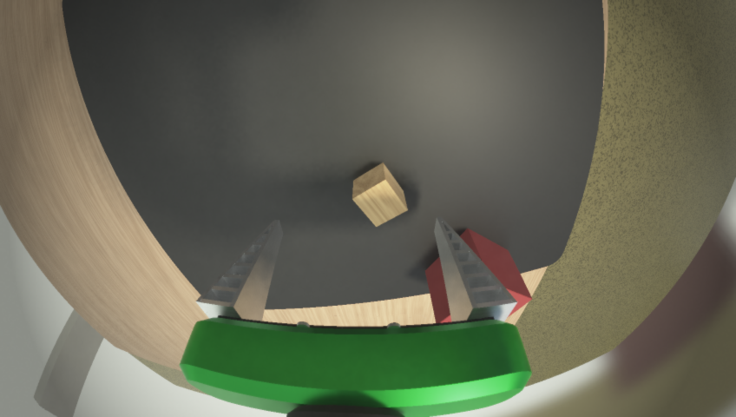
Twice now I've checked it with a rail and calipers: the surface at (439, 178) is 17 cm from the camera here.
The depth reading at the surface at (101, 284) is 27 cm.
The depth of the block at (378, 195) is 15 cm.
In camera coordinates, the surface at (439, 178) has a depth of 17 cm.
